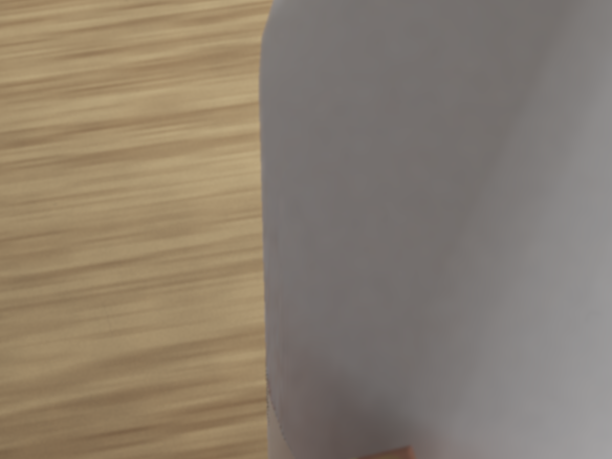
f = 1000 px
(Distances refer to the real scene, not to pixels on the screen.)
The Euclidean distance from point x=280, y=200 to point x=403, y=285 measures 2.4 centimeters.
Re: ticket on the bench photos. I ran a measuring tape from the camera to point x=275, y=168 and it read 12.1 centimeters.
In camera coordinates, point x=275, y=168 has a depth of 12.1 centimeters.
